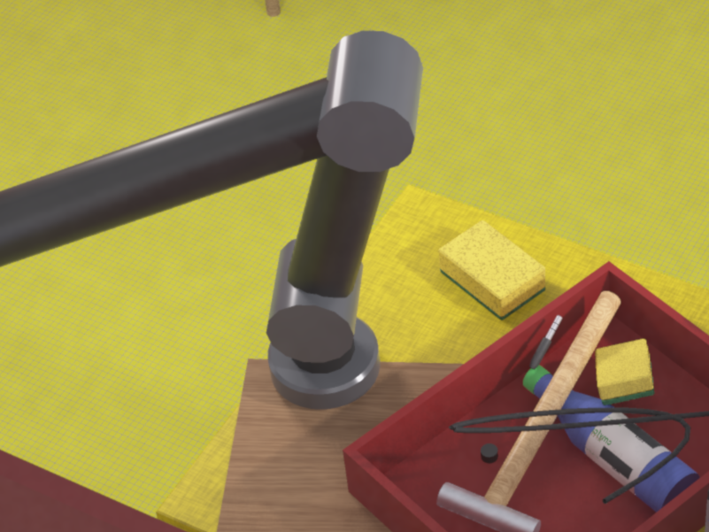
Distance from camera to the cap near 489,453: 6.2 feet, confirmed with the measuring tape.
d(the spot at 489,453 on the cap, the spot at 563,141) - 4.5 feet.
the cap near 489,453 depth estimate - 6.2 feet.
